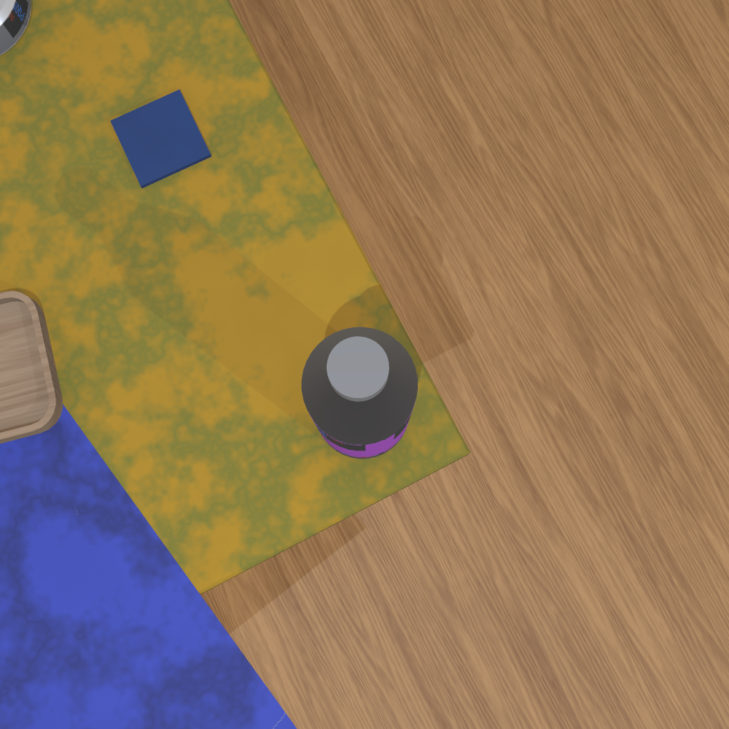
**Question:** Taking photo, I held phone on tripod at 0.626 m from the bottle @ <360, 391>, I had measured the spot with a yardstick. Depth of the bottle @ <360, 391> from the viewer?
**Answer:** 0.626 m

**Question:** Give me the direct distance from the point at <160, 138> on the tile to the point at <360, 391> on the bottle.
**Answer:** about 0.41 m

